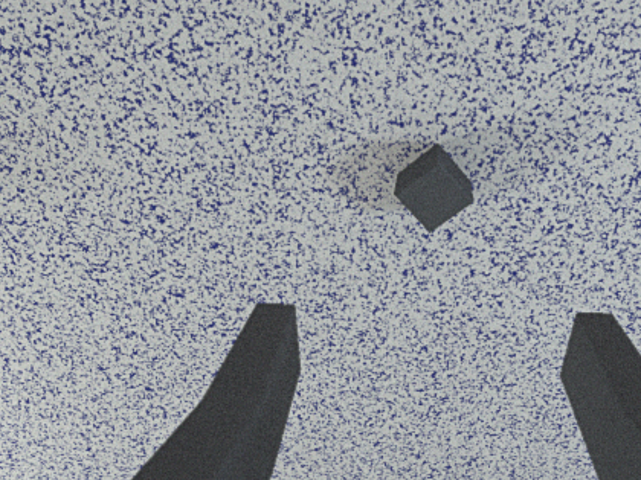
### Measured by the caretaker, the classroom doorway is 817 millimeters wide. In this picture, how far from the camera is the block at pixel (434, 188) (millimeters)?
205 millimeters

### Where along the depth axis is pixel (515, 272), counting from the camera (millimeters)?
248 millimeters

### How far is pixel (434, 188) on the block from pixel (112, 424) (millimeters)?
304 millimeters

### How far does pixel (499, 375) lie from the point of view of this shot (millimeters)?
289 millimeters

